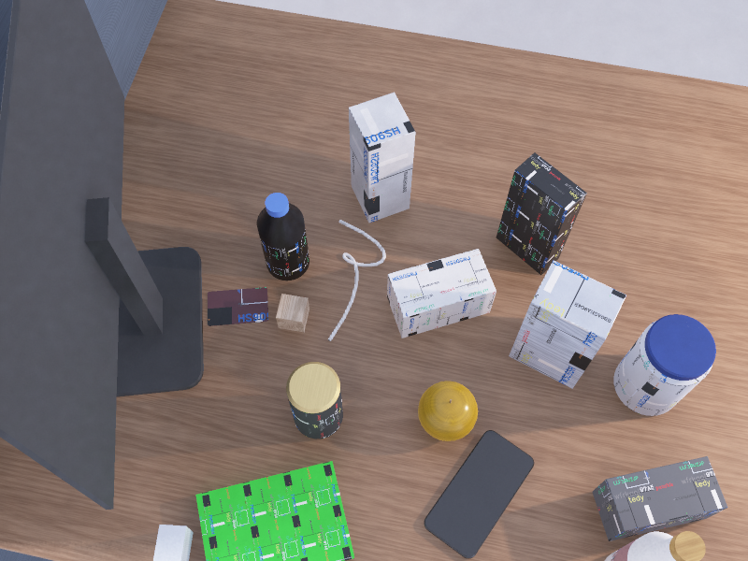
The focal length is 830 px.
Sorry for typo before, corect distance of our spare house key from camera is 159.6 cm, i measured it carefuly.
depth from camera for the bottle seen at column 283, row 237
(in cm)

110.1

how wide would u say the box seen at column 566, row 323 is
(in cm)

9.5

